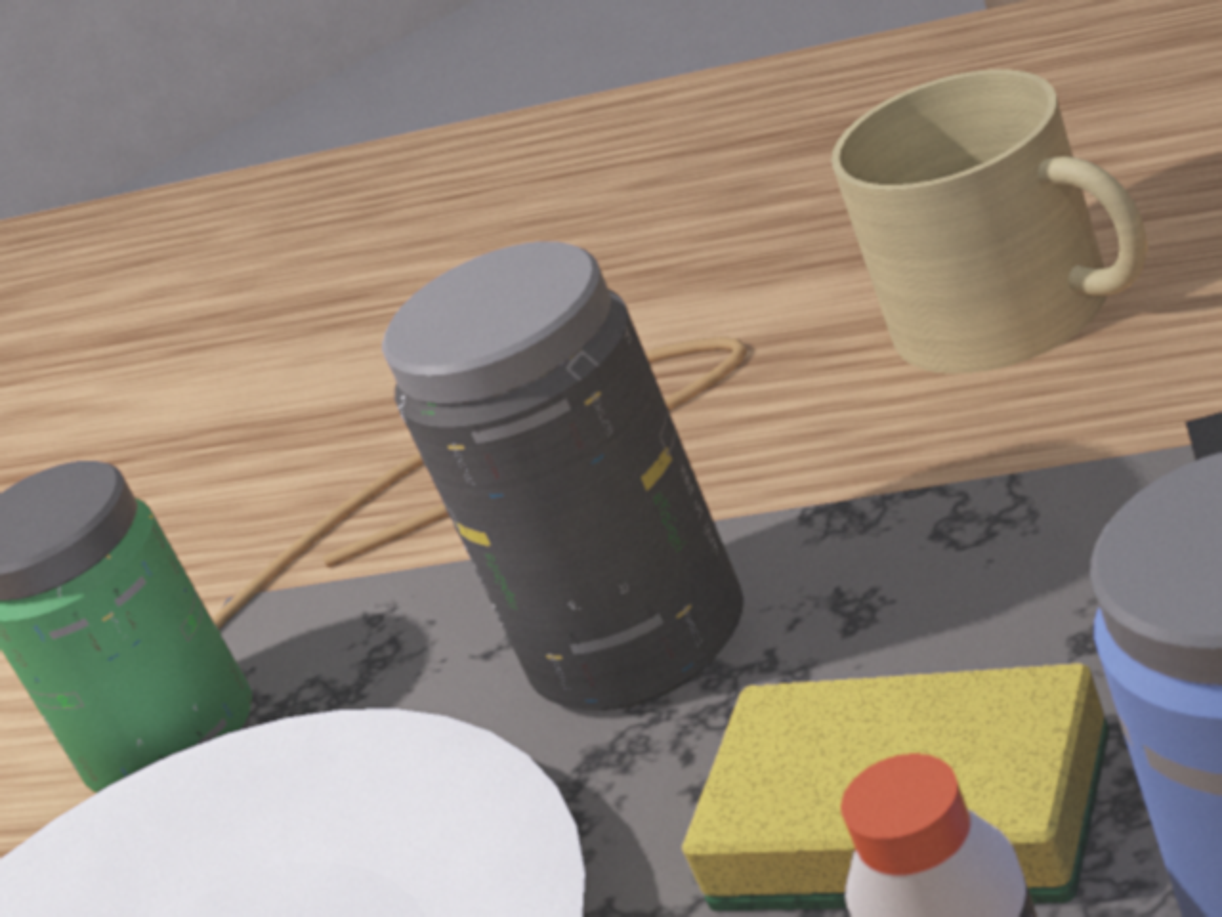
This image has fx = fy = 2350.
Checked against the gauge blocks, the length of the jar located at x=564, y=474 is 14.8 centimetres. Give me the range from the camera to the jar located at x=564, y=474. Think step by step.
Actual size = 14.8 cm (from the question)
Edge pixels: (466, 261), (671, 690)
Apparent size = sqrt((671 - 466)^2 + (690 - 261)^2) = 475 px
Distance = focal length * actual size / apparent size = 2350 * 14.8 / 475 = 73.2 cm
